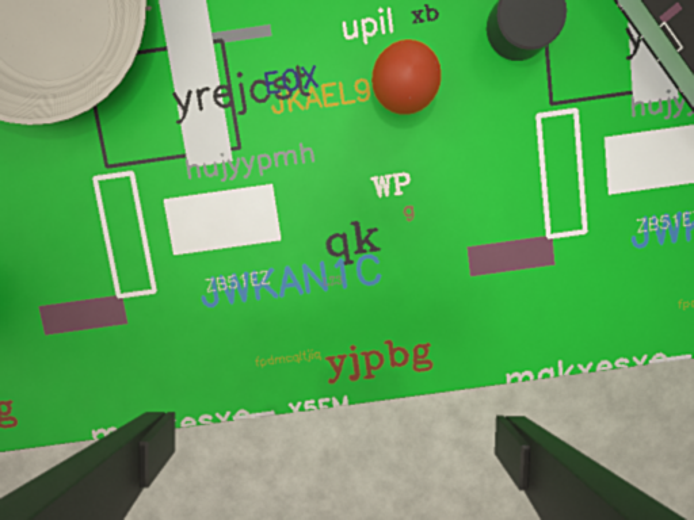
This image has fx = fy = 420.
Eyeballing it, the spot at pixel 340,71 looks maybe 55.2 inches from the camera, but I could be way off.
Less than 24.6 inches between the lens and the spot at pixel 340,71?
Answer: yes
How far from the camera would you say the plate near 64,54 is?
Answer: around 10.8 inches
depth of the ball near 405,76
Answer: around 9.5 inches
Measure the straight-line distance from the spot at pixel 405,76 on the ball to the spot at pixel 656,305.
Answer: around 9.4 inches
